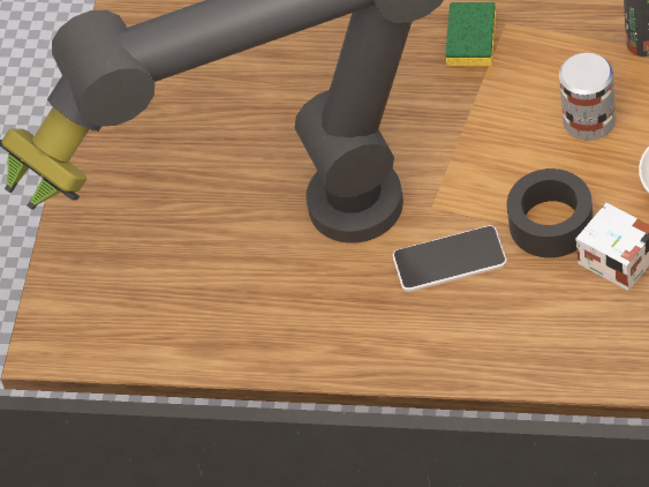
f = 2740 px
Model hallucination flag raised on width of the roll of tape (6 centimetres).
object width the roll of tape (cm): 11
